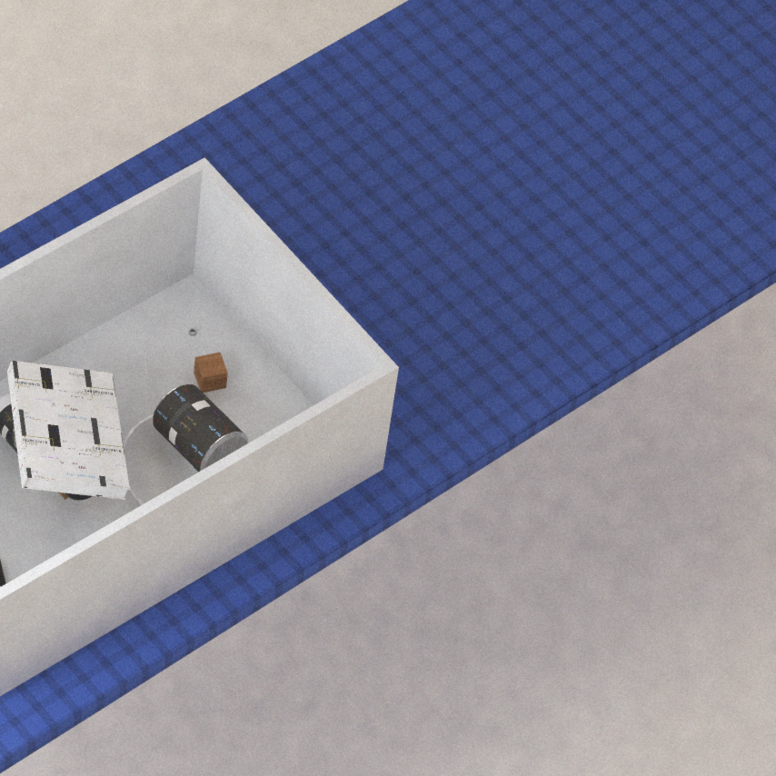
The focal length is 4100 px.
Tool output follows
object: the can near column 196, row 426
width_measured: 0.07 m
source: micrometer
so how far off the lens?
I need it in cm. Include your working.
True size = 7.0 cm (given)
Edges: (176, 448), (217, 407)
Size in the image = sqrt((217 - 176)**2 + (448 - 407)**2) = 58 px
Depth = focal length * true size / size in the image = 4100 * 7.0 / 58 = 494.8 cm
